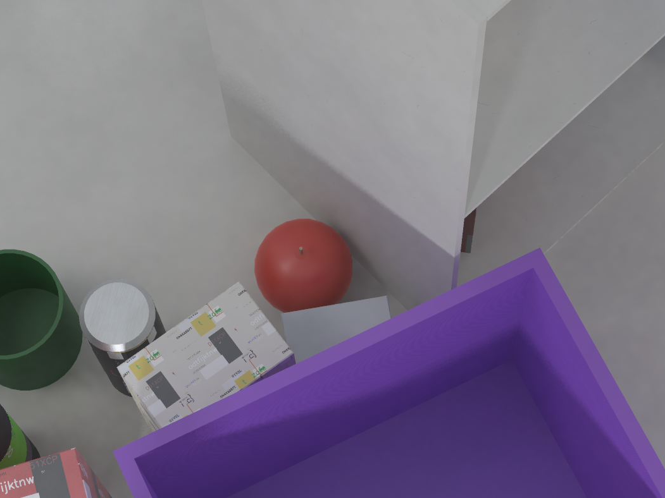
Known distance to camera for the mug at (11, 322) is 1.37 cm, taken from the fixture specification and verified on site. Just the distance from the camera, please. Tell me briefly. Roughly 1.37 meters. The 1.37 cm figure must have the wrong number or unit.
